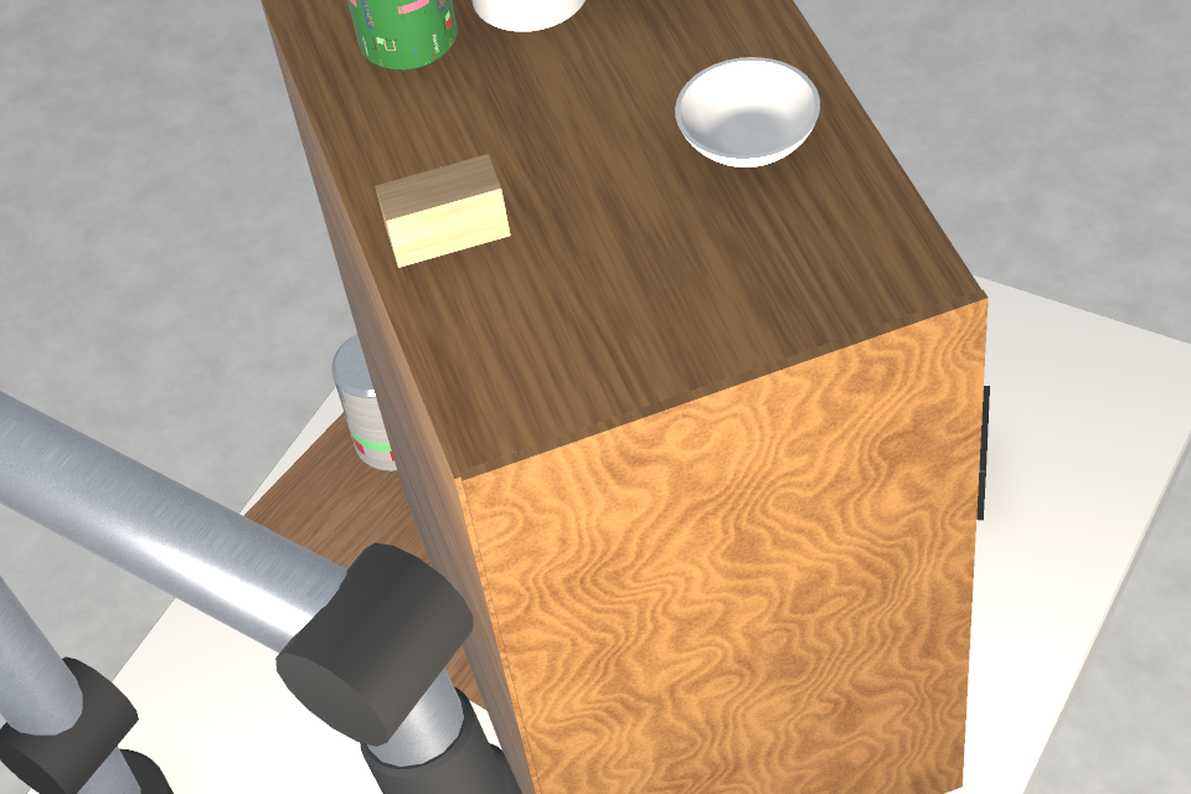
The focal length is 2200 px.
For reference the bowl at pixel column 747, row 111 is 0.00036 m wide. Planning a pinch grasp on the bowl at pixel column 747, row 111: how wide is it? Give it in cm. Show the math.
0.00036 m can't be right, so I'll go by the picture.
Distance from the camera: about 129.9 cm
Endpoints: (675, 112), (818, 112)
Apparent span = 818 - 675 = 143 px
True span = distance from the camera * apparent span / focal length = 129.9 * 143 / 2200 = 8.4 cm
